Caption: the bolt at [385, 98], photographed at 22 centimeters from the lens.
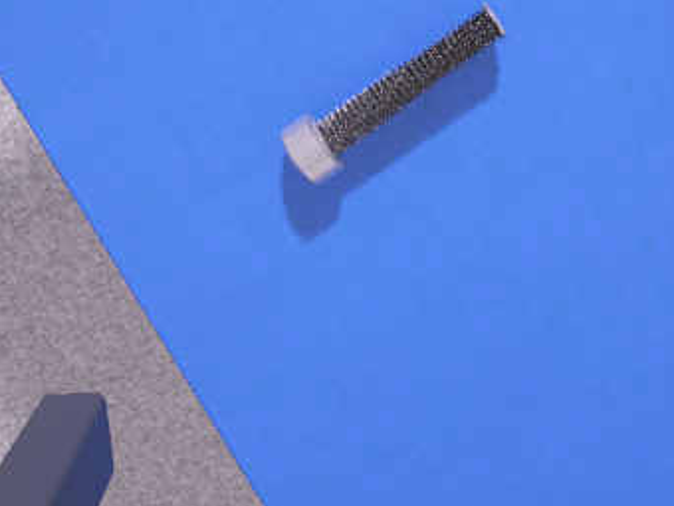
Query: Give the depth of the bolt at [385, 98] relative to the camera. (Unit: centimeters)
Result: Depth: 22 centimeters.
